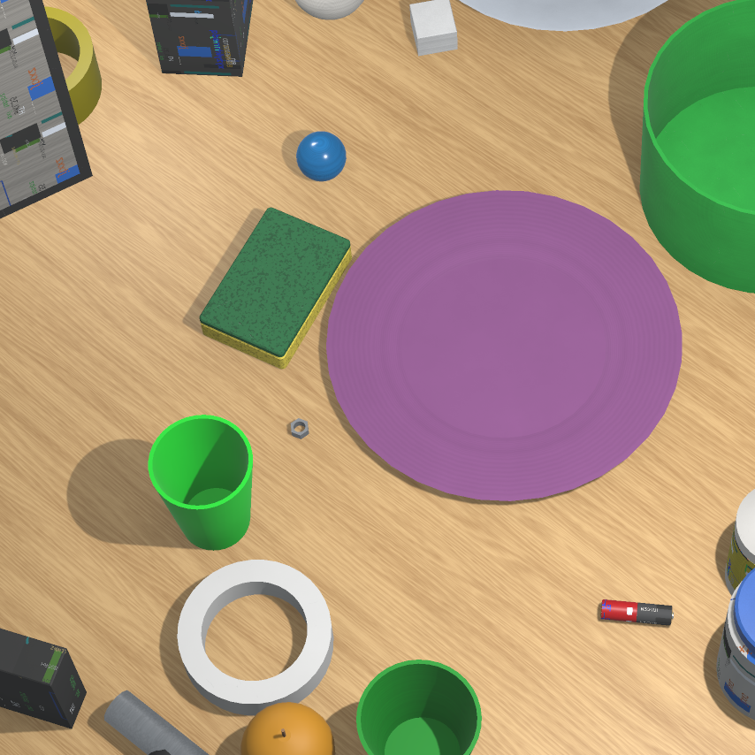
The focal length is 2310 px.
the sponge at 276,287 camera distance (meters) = 1.77
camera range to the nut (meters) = 1.74
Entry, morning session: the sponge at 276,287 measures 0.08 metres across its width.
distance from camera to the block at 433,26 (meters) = 1.94
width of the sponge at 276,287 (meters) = 0.08
